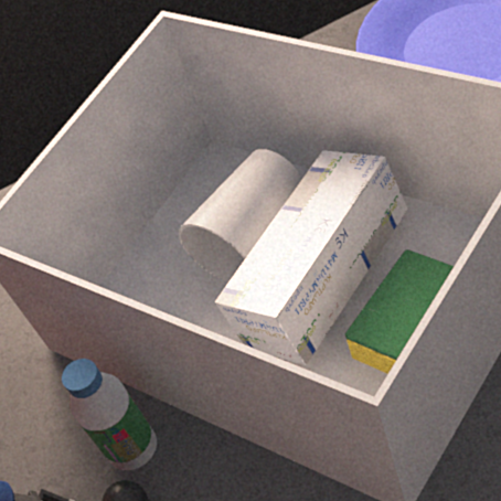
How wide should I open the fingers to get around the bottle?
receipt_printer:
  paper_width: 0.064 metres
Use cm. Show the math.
Depth ≈ 83.2 cm
Opposite edges: (83, 429), (130, 398)
Size in the image = √((130 − 83)² + (429 − 398)²) = 56 px
Focal length ≈ 1000 px
Physical size = depth × size in the image / focal length = 83.2 × 56 / 1000 = 4.7 cm
